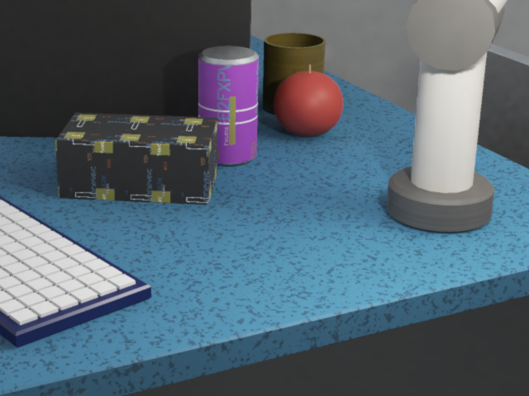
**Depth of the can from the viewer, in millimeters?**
Around 1154 mm

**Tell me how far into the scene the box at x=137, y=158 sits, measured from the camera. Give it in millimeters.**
Around 1077 mm

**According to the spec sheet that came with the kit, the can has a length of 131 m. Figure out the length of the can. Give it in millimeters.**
That 131 m doesn't fit this picture. I'd estimate 131 mm.

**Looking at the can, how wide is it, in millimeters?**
Around 64 mm

